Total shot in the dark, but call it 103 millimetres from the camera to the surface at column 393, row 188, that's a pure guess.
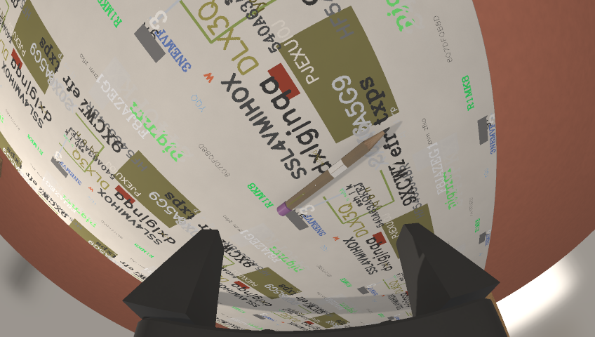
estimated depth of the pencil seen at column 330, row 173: 202 millimetres
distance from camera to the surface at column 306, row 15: 139 millimetres
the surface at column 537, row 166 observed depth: 1053 millimetres
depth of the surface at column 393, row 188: 227 millimetres
